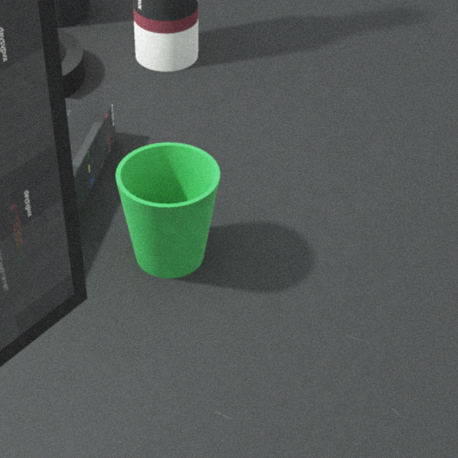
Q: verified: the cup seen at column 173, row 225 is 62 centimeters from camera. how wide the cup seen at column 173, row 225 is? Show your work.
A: Depth = 62.0 cm, as given
Edges: (121, 200), (211, 218)
Apparent size = √((211 - 121)² + (218 - 200)²) = 92 px
Focal length ≈ 910 px
Actual size = depth × apparent size / focal length = 62.0 × 92 / 910 = 6.3 cm
